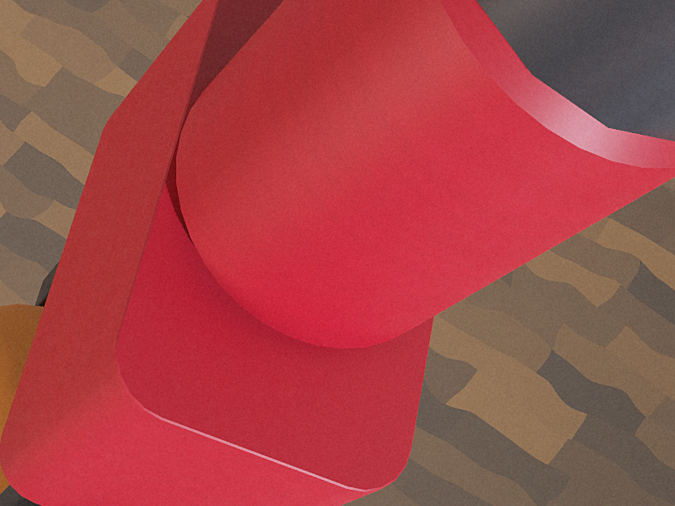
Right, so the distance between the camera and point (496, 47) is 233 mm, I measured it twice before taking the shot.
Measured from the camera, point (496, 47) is 233 mm away.
